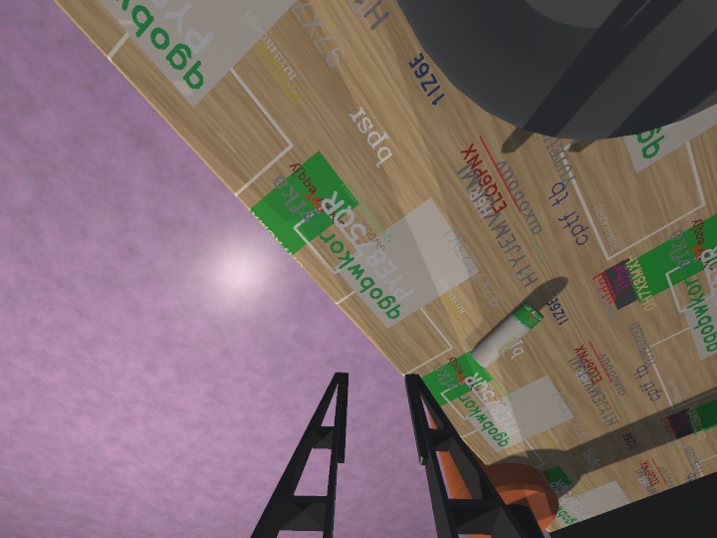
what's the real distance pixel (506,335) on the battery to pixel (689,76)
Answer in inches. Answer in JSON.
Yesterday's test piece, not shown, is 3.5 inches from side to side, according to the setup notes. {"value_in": 5.8}
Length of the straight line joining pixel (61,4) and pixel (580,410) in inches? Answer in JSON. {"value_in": 15.6}
